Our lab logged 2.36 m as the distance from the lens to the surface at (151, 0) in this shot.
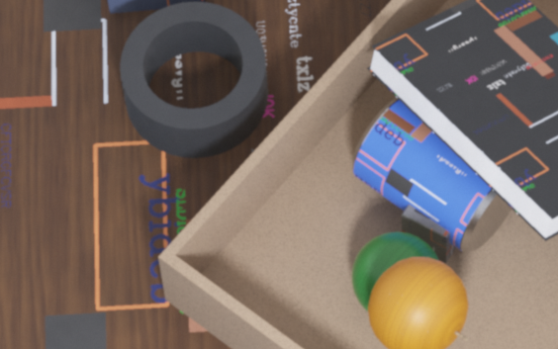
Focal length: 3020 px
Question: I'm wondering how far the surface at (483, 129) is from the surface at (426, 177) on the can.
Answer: 0.06 m

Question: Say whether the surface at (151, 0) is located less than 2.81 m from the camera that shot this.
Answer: Yep.

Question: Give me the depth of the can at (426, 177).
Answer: 2.22 m.

